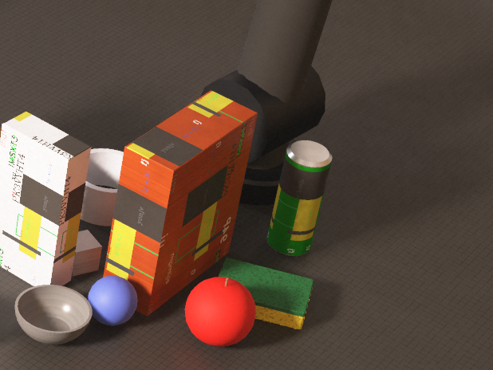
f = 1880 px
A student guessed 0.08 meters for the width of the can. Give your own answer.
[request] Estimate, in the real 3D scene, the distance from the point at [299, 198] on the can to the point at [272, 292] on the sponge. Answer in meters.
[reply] It's about 0.12 meters.
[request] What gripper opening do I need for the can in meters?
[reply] roughly 0.05 meters
